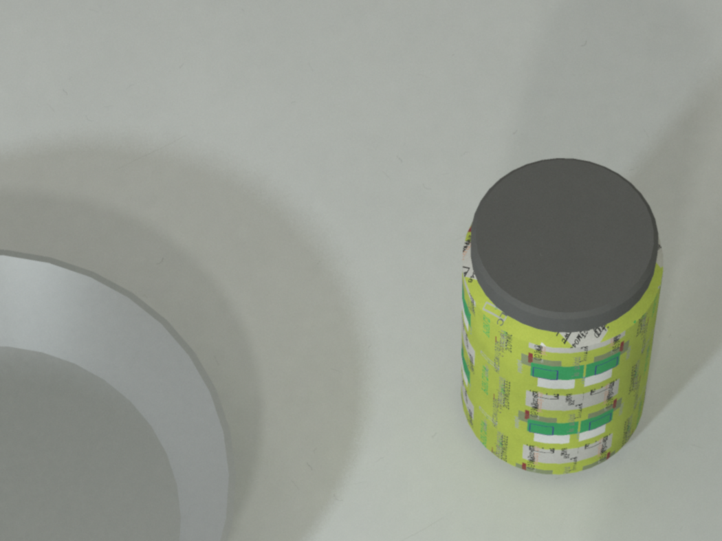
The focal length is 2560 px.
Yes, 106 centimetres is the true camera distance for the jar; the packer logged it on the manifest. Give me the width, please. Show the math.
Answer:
Depth = 106.0 cm (as stated)
Edges: (462, 315), (656, 317)
Apparent size = sqrt((656 - 462)**2 + (317 - 315)**2) = 194 px
Real size = depth * apparent size / focal length = 106.0 * 194 / 2560 = 8.0 cm
